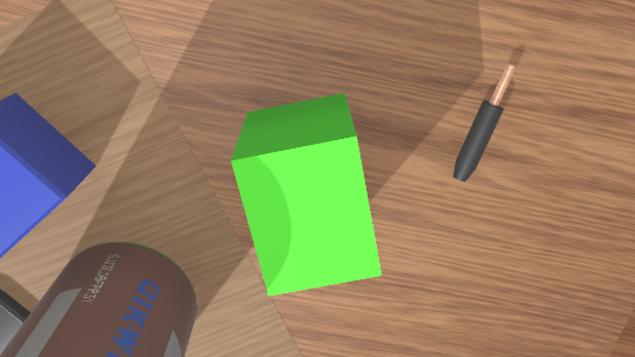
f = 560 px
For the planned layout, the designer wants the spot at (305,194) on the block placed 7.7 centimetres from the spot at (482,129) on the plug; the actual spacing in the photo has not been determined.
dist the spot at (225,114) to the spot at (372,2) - 7.6 centimetres
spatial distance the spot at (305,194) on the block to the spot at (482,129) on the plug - 8.9 centimetres
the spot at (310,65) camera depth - 23 centimetres
